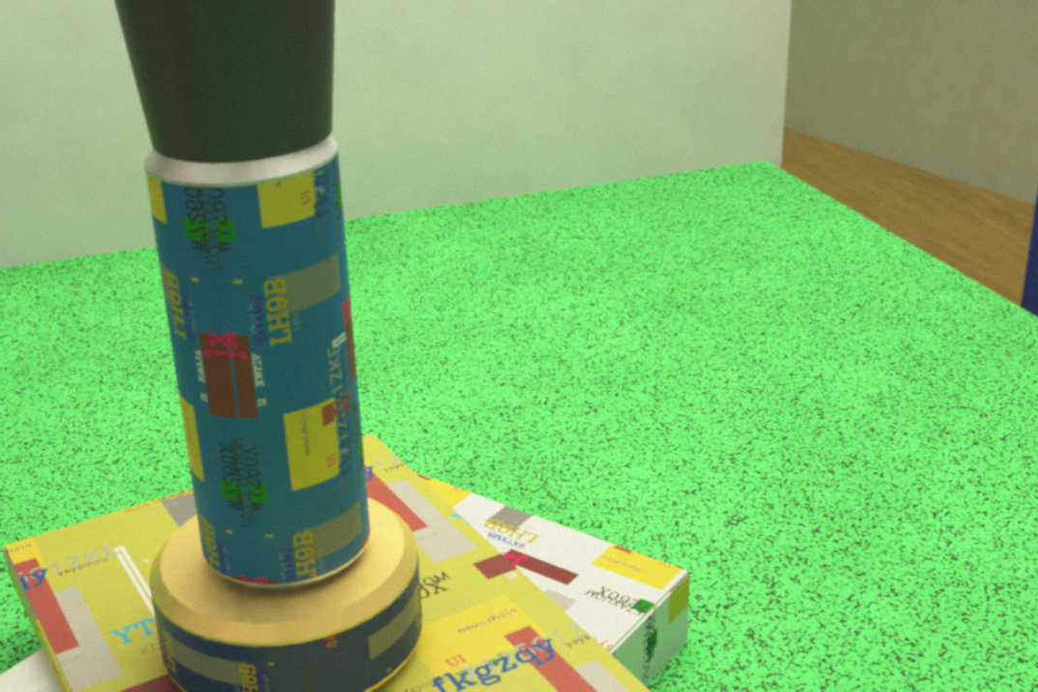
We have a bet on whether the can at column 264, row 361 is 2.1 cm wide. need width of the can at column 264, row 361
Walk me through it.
Distance ≈ 38.3 cm
Edge pixels: (176, 373), (354, 357)
Size in the image = sqrt((354 - 176)^2 + (373 - 357)^2) = 179 px
Focal length ≈ 1340 px
Real size = distance * size in the image / focal length = 38.3 * 179 / 1340 = 5.1 cm
